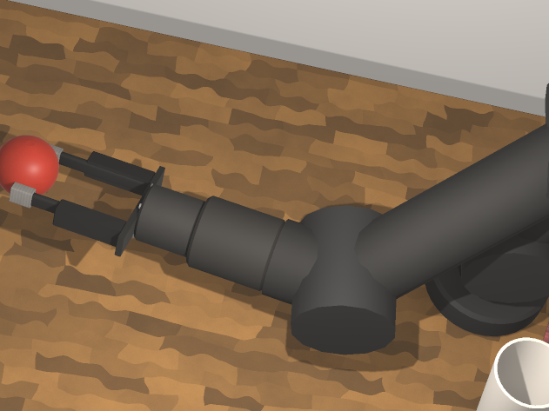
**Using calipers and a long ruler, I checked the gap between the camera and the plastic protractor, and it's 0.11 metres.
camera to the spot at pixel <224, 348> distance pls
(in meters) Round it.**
It's about 1.7 metres away.

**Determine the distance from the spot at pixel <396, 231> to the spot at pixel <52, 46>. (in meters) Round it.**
I get 0.5 metres.

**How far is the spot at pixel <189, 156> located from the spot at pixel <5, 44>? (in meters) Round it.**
I get 0.2 metres.

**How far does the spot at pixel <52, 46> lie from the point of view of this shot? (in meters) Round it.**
Roughly 1.9 metres.

